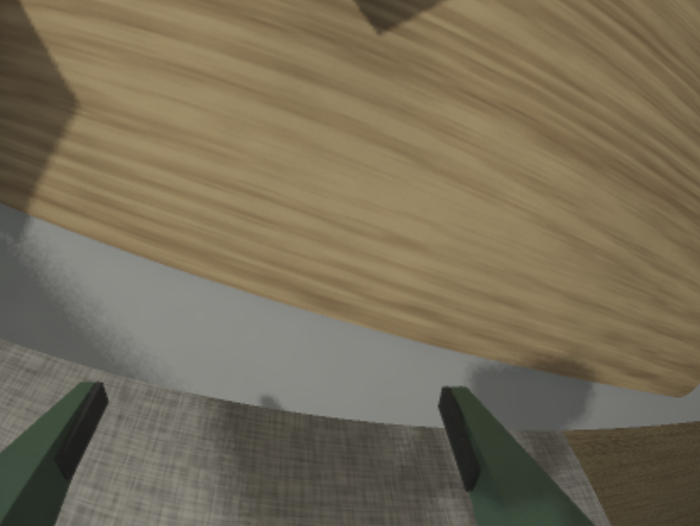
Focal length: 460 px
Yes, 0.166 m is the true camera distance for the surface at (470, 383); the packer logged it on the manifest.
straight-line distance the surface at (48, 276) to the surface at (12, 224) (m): 0.022
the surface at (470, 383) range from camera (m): 0.166
